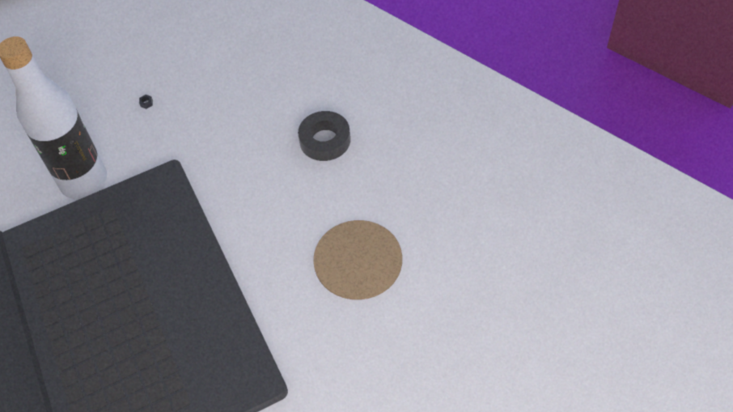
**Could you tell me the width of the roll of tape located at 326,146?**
62 millimeters

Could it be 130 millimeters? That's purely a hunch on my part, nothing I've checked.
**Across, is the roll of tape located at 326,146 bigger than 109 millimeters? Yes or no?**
no

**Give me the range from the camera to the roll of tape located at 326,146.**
1006 millimeters

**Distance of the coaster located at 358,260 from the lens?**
927 millimeters

